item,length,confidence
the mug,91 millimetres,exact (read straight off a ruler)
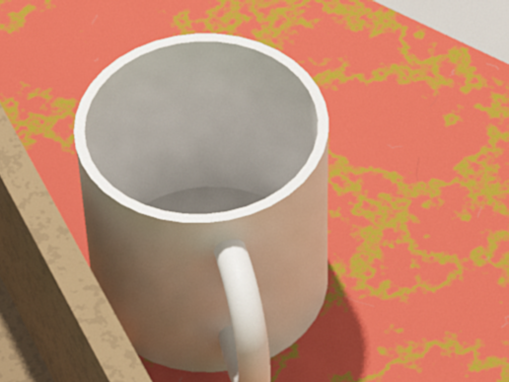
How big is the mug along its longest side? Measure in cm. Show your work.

Actual span = 9.1 cm, as given
There's nothing to calculate: the length is 9.1 cm.
